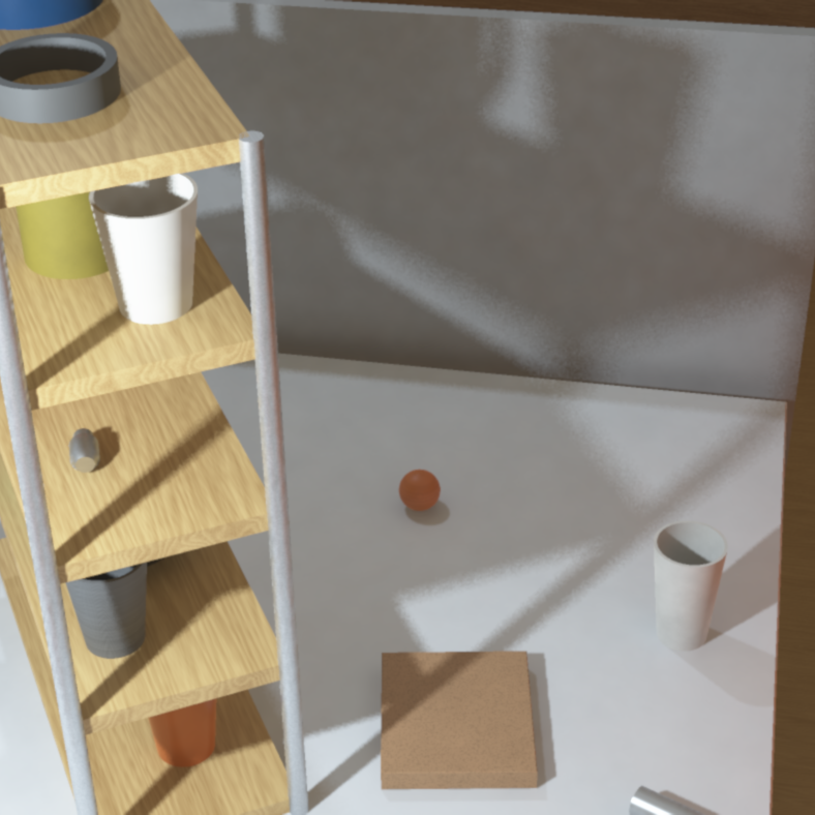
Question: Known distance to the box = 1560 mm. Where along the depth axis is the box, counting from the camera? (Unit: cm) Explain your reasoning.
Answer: Depth = 156.0 cm (from the question)
There's nothing to calculate: the depth is 156.0 cm.
